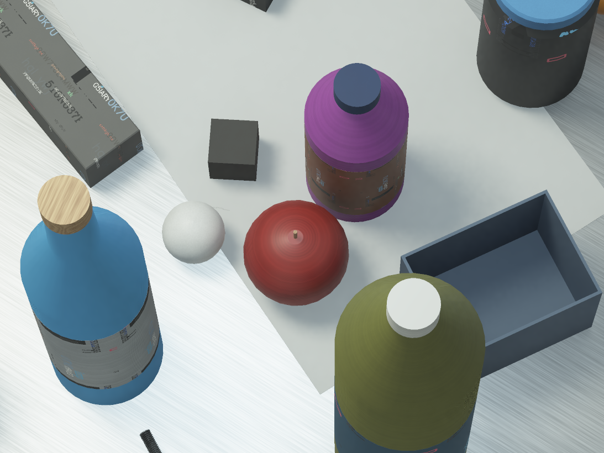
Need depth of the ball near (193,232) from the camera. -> Approx. 5.7 feet
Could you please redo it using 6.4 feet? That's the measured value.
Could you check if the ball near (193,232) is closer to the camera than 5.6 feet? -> No
